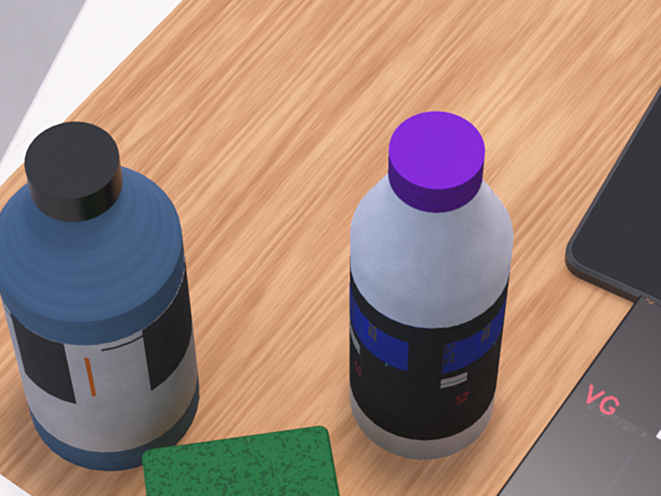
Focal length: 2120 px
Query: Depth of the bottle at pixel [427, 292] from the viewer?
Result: 0.682 meters
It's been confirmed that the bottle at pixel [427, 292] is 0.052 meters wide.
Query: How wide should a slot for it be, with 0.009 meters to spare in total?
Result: 0.061 meters
